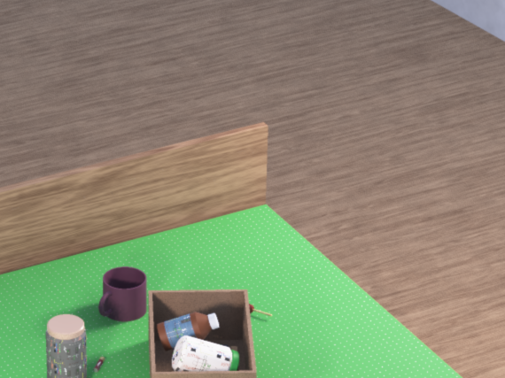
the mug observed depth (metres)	4.52
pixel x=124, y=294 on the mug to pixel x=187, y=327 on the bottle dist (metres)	0.26
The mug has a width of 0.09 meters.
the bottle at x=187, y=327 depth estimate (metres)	4.18
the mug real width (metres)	0.09
